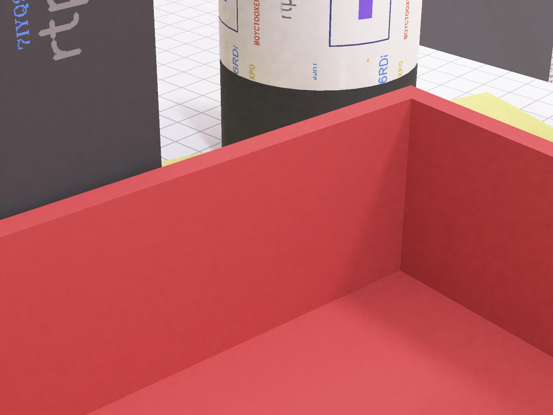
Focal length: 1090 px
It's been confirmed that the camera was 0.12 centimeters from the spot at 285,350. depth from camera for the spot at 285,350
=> Roughly 31 centimeters. The 0.12 centimeters figure must have the wrong number or unit.
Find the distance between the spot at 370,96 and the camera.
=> 39.1 centimeters
